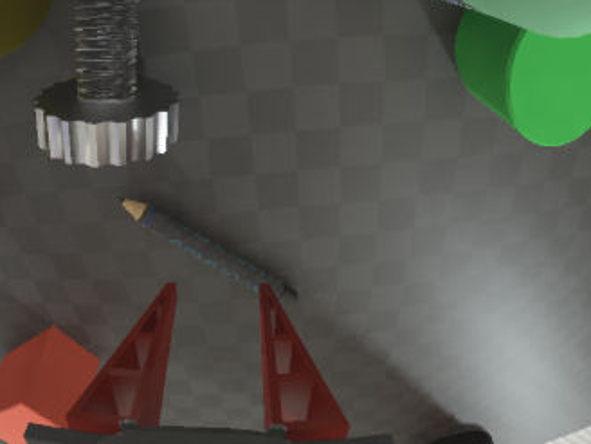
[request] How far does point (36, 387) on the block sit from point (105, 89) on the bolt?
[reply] 16.3 centimetres
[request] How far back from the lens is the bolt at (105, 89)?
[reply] 11.6 centimetres
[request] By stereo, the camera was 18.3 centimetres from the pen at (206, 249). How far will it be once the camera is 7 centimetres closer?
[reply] 11.3 centimetres
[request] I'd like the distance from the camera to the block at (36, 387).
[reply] 18.6 centimetres
